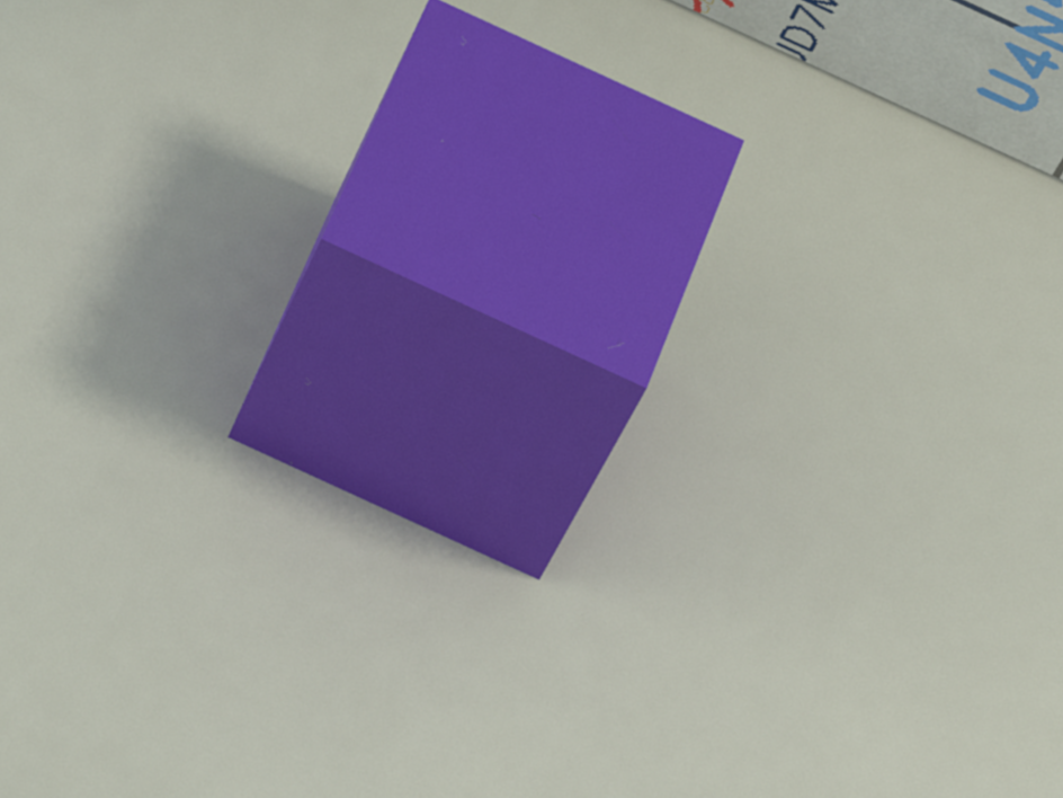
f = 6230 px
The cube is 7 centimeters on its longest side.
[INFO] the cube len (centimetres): 7
